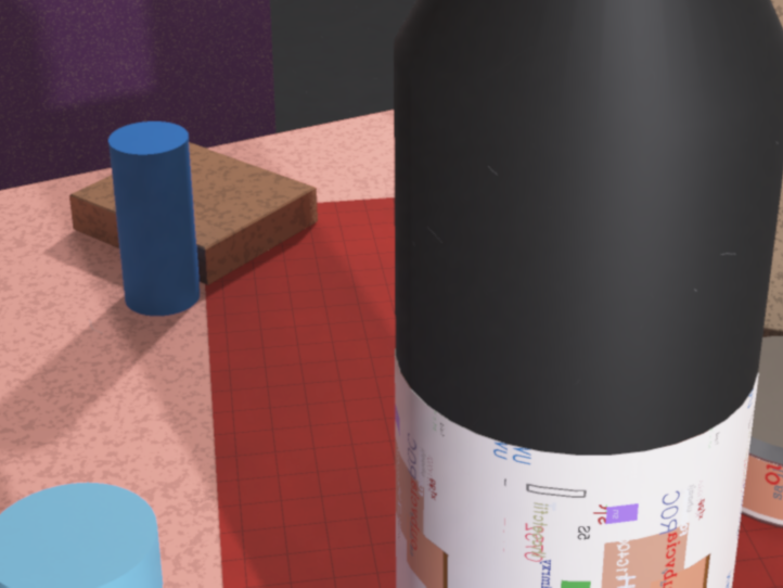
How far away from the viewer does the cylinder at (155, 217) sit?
roughly 25 inches
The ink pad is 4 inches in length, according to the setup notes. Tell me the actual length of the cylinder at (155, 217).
roughly 3 inches
